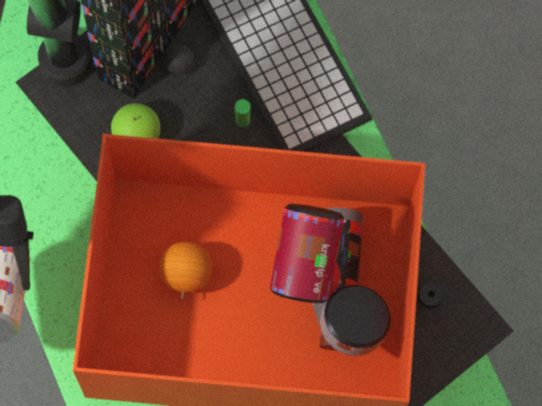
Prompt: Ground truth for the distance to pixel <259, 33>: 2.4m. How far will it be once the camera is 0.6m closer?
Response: 1.8m.

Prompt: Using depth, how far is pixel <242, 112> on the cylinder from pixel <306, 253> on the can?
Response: 0.29m.

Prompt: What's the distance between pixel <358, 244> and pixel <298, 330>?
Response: 0.14m.

